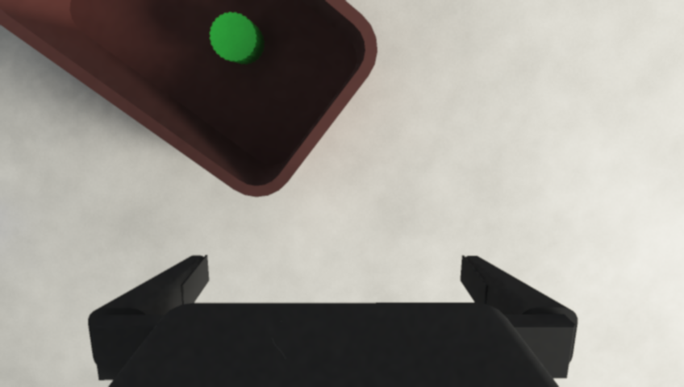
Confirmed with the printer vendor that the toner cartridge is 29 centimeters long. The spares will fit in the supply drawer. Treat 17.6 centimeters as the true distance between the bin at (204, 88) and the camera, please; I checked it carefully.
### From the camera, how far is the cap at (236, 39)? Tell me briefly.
15.3 centimeters.

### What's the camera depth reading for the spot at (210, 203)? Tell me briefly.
19.1 centimeters.

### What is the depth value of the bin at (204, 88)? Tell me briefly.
17.6 centimeters from the camera.

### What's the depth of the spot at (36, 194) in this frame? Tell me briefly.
Depth: 18.7 centimeters.

